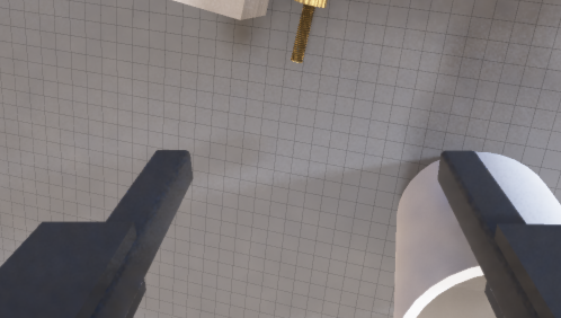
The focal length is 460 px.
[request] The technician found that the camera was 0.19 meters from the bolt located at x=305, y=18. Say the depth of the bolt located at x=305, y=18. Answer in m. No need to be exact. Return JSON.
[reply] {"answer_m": 0.19}
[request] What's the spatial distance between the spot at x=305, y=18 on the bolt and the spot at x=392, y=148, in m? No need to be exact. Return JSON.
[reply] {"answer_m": 0.07}
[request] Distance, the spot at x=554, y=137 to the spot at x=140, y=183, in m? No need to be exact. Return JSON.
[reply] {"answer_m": 0.17}
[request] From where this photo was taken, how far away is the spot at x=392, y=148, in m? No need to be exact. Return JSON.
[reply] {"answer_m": 0.21}
